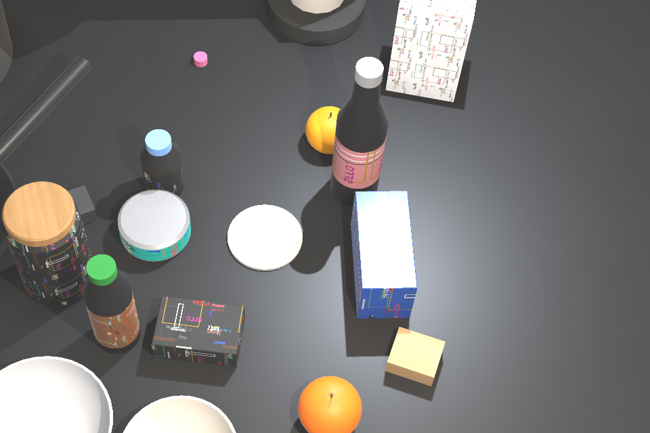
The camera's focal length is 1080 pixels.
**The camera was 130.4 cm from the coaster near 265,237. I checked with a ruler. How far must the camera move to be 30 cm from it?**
It works out to 100.4 cm.

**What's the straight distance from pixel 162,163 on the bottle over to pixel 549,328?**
Straight line: 49.4 cm.

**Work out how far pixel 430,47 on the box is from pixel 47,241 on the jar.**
Straight line: 53.6 cm.

